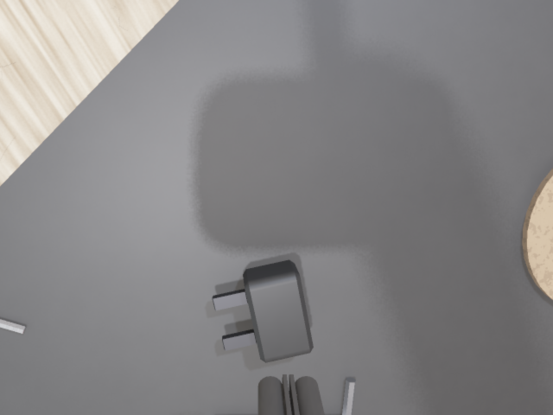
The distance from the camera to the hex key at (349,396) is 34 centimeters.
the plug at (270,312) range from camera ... 29.4 centimeters.
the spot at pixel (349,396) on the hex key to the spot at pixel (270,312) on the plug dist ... 9.7 centimeters.
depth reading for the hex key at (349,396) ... 34 centimeters.
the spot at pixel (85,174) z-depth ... 29.1 centimeters.
